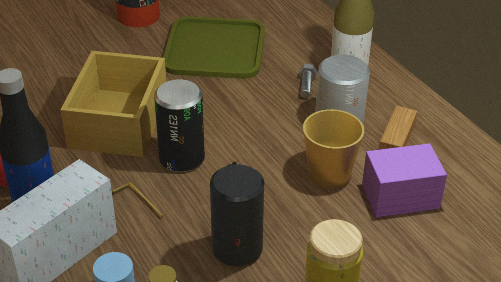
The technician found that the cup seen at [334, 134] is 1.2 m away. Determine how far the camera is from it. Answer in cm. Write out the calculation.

Depth = 120.0 cm (from the question)
There's nothing to calculate: the depth is 120.0 cm.
